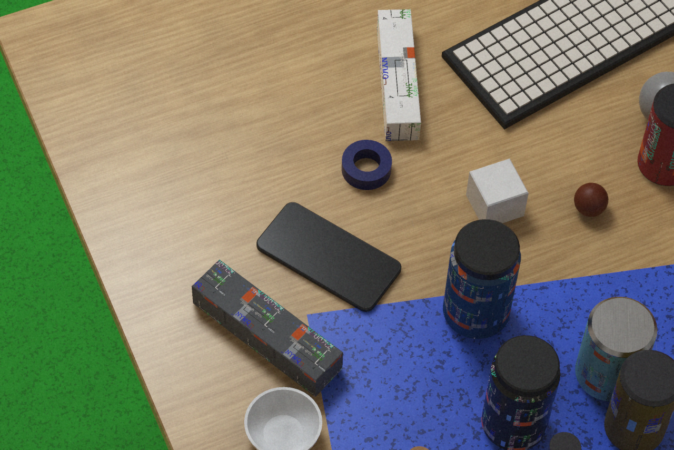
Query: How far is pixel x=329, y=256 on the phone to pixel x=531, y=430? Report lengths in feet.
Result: 1.1 feet
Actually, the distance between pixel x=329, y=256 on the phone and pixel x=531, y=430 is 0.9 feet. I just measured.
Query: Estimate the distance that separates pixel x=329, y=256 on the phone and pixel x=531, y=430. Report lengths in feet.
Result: 0.9 feet
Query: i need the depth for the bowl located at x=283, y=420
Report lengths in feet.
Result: 5.6 feet
